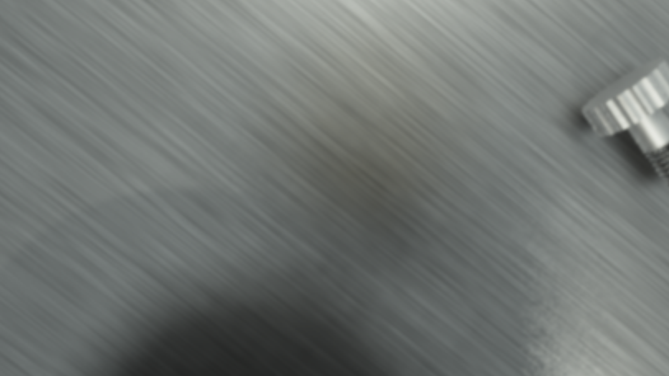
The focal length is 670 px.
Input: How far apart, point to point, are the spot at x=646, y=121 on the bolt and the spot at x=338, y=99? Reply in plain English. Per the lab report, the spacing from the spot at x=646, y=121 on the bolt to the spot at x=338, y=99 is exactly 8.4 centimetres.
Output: A straight line from the spot at x=646, y=121 on the bolt to the spot at x=338, y=99 would be 8.4 centimetres long.
